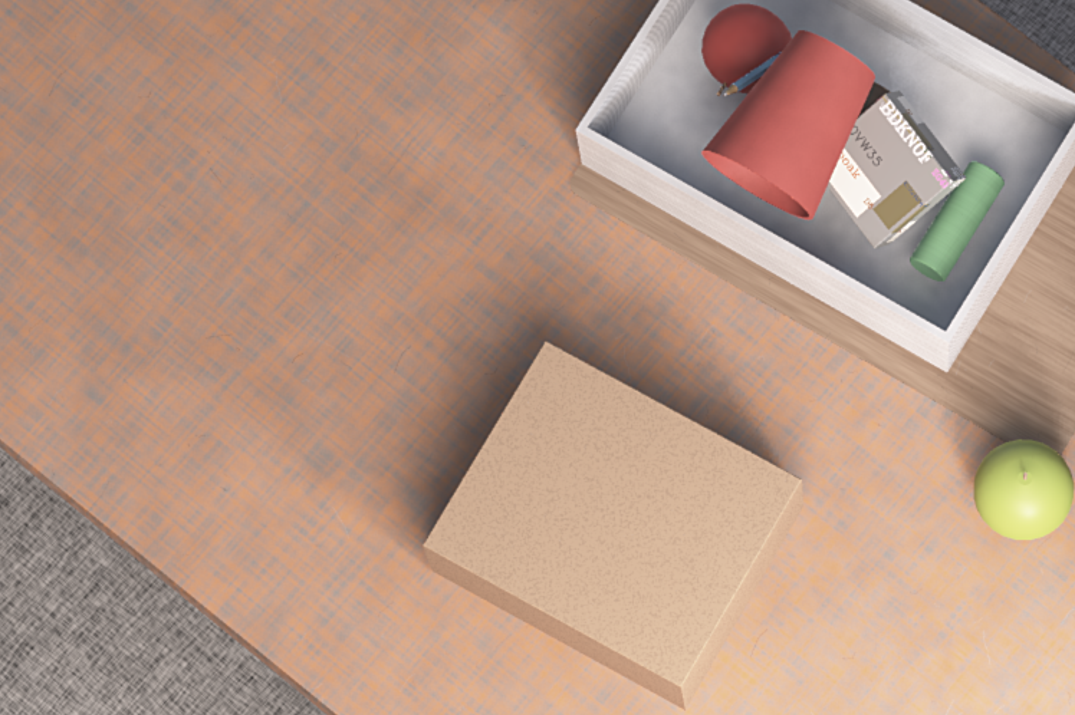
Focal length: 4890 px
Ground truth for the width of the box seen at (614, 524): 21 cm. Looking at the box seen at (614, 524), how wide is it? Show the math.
Actual size ~ 21.0 cm (your figure)
So the width is 21.0 cm.
